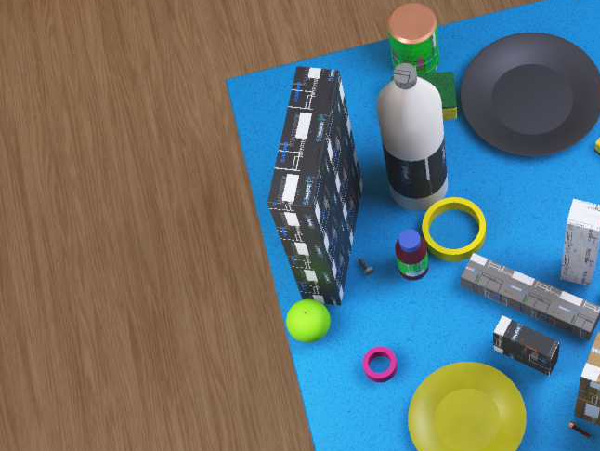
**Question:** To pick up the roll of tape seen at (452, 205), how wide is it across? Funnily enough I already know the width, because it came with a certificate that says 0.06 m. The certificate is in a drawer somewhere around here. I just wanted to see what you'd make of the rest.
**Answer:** 0.06 m

